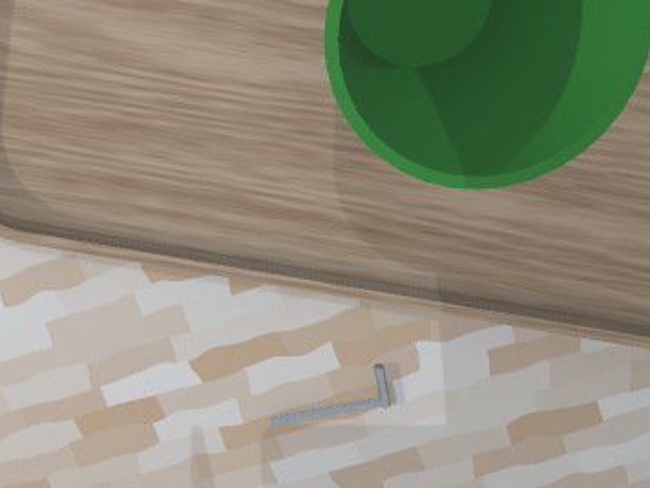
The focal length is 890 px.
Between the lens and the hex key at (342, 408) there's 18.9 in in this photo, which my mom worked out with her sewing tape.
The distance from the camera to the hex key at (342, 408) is 18.9 in.
